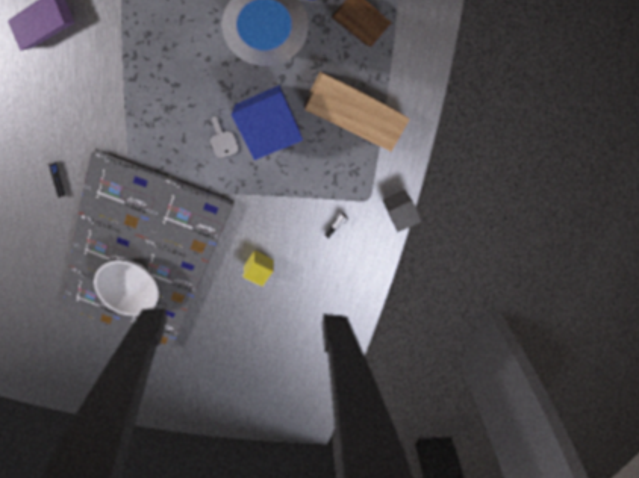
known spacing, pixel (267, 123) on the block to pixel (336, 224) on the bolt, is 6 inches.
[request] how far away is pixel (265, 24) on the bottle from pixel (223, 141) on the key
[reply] 8.6 inches.
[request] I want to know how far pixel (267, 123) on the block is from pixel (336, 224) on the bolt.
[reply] 6 inches.
